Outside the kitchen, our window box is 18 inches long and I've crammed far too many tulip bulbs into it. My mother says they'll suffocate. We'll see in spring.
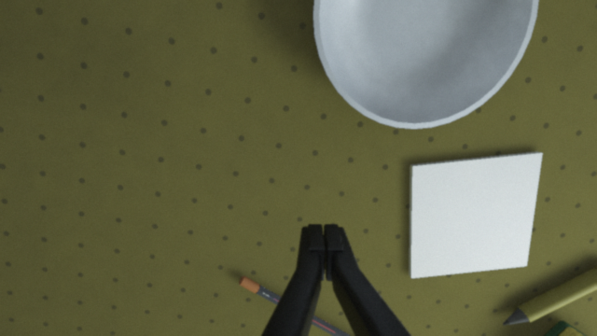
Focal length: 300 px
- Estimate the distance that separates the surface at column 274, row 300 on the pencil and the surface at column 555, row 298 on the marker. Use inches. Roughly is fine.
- 8 inches.
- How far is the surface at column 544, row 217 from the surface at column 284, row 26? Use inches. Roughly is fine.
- 9 inches.
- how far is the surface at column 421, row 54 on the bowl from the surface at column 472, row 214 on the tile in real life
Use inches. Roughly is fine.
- 5 inches.
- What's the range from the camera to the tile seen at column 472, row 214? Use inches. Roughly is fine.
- 8 inches.
